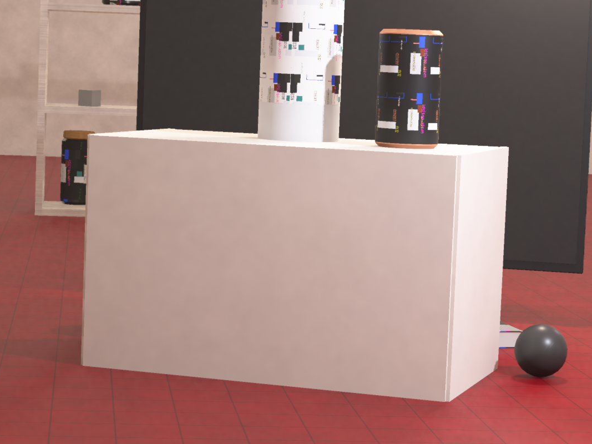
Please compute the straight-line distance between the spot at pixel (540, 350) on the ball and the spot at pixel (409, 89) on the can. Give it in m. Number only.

0.32

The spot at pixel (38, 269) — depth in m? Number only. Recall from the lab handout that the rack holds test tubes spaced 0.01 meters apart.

2.78

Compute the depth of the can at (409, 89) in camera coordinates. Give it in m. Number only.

1.91

